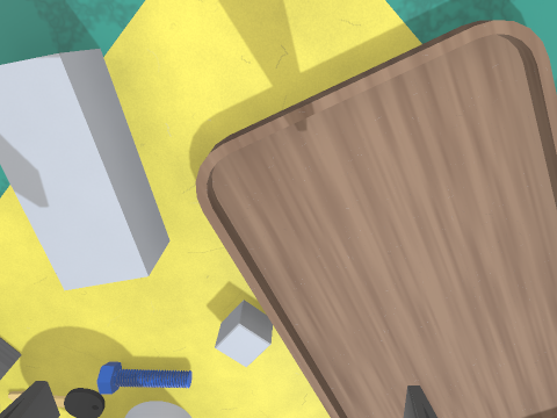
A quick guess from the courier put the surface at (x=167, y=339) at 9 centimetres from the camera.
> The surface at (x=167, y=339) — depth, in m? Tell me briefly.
Roughly 0.247m.
